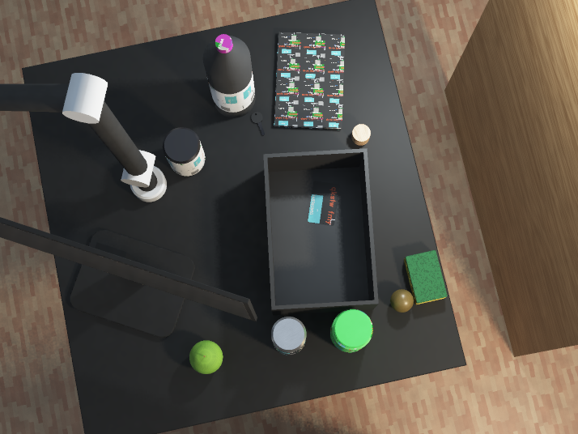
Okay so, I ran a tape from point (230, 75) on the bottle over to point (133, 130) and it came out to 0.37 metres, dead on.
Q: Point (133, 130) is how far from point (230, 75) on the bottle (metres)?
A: According to the information above, 0.37 metres.
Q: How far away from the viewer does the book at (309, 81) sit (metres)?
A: That's 2.21 metres.
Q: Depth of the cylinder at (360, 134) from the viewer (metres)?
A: That's 2.17 metres.
